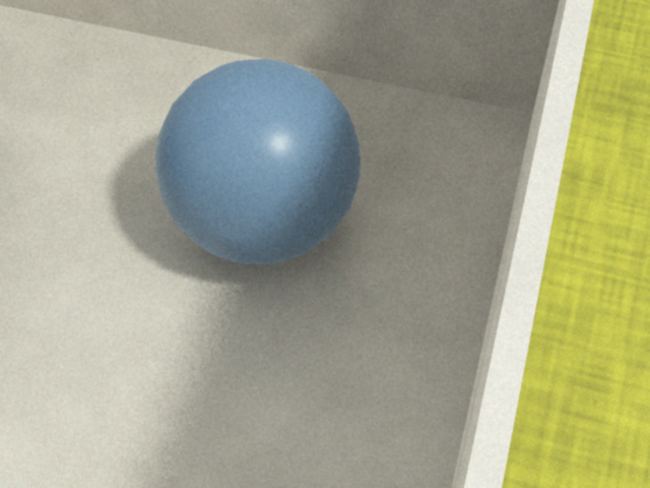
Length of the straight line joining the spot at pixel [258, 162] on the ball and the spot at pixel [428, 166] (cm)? 9.6cm
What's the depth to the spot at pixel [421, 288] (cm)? 39.2cm
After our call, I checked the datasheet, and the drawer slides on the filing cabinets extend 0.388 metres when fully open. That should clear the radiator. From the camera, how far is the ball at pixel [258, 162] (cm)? 34.7cm
